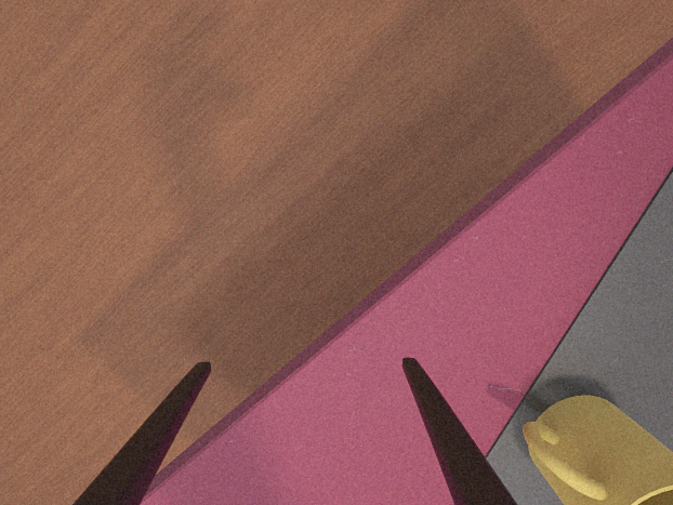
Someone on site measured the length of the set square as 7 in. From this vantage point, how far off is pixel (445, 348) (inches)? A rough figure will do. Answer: 10
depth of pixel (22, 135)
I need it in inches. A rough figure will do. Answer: 33
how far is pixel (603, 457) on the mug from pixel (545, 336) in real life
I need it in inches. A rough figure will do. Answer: 3
